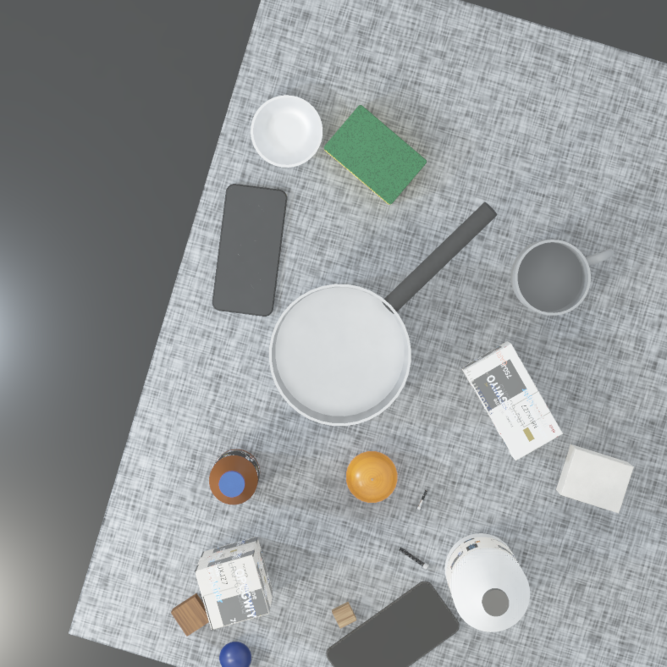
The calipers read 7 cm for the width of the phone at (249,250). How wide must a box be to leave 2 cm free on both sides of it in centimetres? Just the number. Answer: 11
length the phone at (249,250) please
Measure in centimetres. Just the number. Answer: 15
